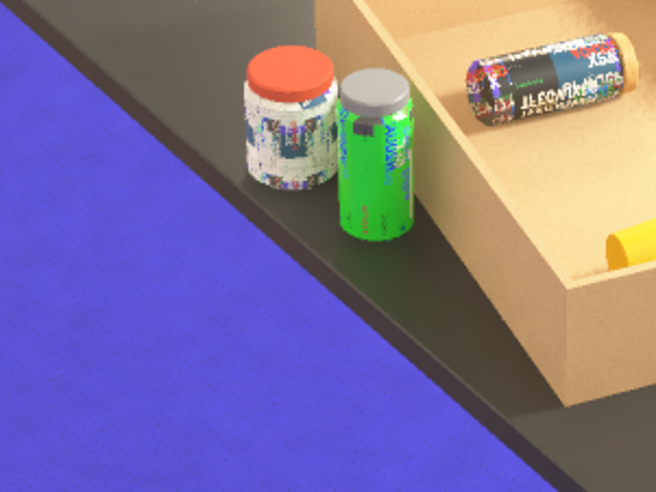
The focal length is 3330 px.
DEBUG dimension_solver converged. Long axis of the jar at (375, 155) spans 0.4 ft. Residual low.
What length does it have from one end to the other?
0.4 ft
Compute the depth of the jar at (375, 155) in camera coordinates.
7.5 ft
